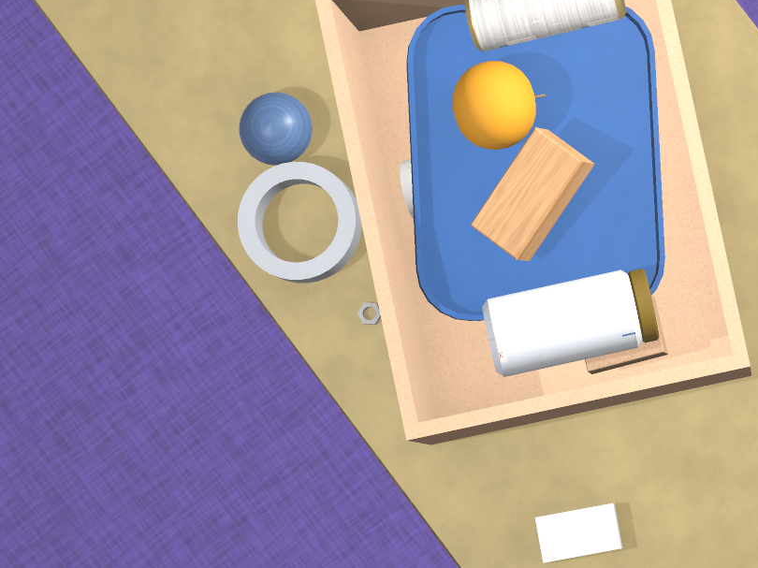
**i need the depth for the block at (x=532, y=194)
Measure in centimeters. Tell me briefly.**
Approximately 306 cm.

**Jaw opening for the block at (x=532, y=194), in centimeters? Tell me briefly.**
Around 6 cm, I'd say.

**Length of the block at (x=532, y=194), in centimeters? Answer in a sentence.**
It's about 11 cm long.

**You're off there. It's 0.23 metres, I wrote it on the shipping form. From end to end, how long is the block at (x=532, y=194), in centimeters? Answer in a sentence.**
The answer is 23 cm.

